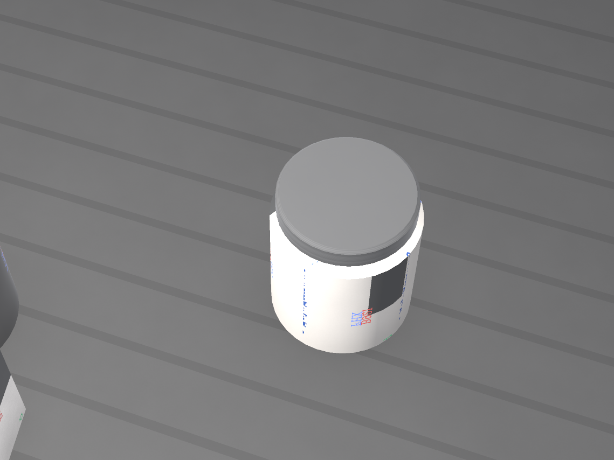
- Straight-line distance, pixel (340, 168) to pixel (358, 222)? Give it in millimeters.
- Around 36 millimetres.
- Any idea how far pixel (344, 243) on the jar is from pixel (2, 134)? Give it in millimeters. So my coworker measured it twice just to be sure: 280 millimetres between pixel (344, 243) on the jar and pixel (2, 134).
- 280 millimetres.
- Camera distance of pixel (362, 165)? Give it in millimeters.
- Around 592 millimetres.
